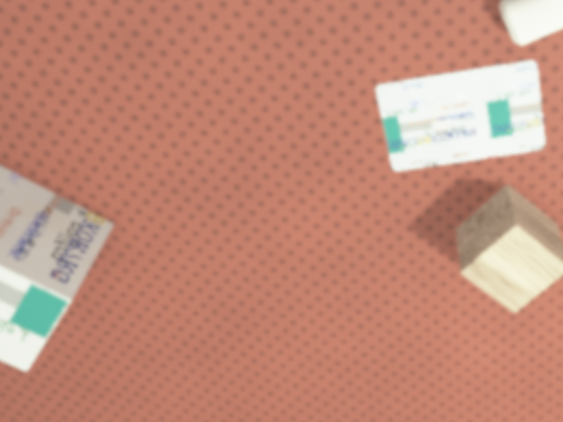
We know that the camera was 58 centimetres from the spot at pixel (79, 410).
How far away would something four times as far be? 232 centimetres
